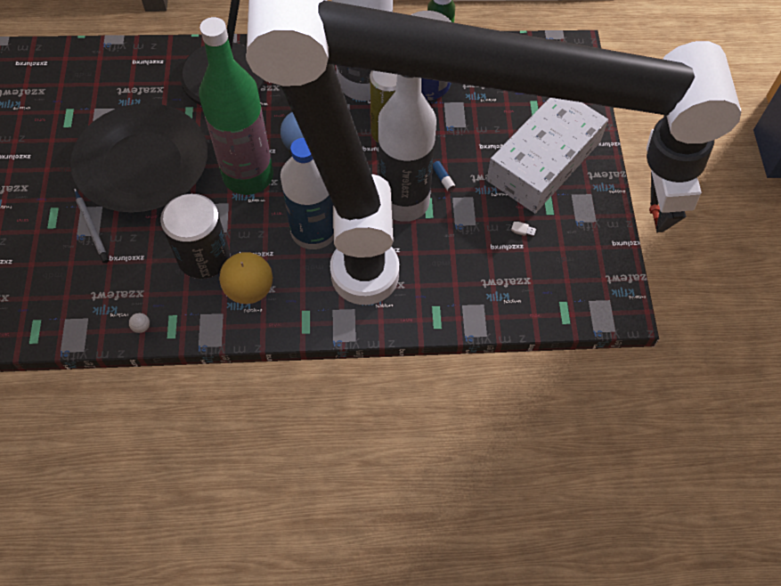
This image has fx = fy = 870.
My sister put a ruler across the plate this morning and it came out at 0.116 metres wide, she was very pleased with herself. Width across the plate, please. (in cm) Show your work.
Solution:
Real span = 11.6 cm (as stated)
There's nothing to calculate: the width is 11.6 cm.
